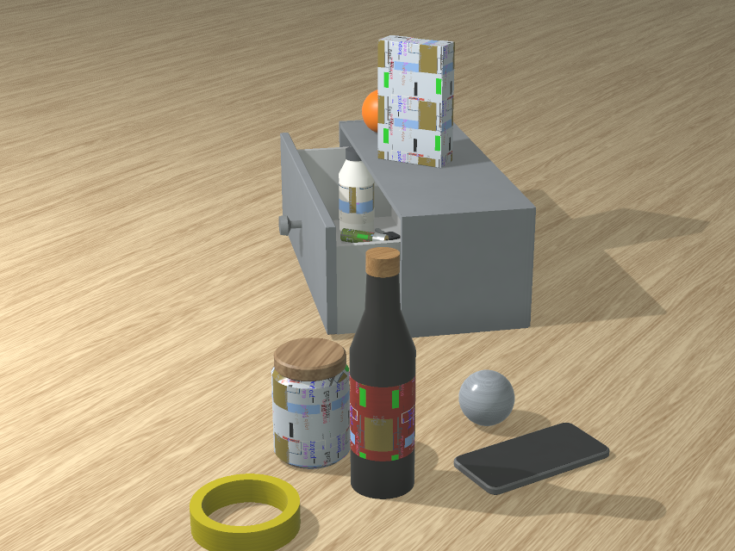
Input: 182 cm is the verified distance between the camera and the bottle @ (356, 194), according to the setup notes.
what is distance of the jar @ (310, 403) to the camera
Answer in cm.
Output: 122.4
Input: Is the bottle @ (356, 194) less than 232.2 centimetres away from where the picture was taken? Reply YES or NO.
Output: YES
